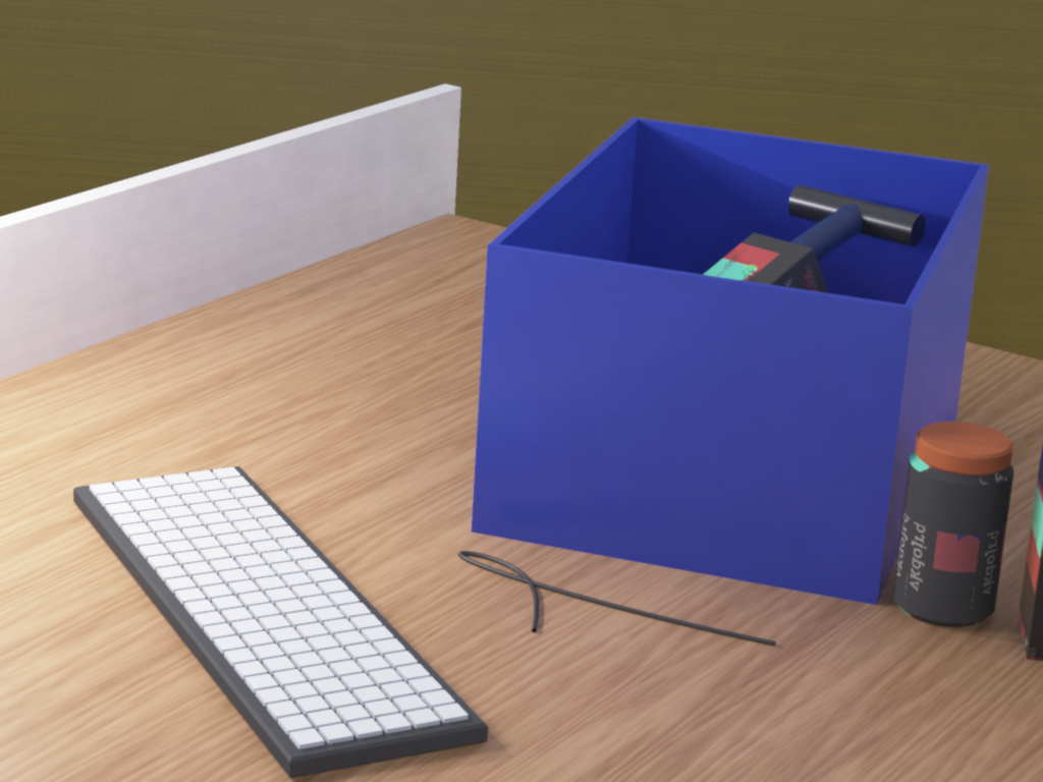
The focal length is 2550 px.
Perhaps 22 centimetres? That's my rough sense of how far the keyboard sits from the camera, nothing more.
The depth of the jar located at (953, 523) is 173 centimetres.
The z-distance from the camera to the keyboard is 166 centimetres.
